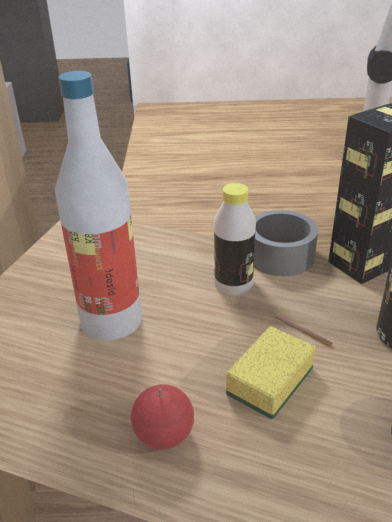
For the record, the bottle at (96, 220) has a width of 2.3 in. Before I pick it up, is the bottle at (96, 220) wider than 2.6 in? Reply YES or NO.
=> NO
